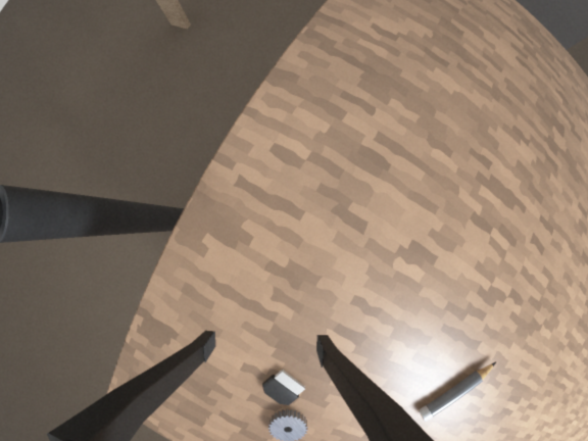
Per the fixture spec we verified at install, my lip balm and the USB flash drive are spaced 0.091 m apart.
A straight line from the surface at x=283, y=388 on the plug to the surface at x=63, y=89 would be 1.978 m long.
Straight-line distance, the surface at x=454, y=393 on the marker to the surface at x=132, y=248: 1.325 m.
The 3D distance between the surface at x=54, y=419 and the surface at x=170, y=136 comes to 2.319 m.
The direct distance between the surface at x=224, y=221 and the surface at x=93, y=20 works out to 2.101 m.
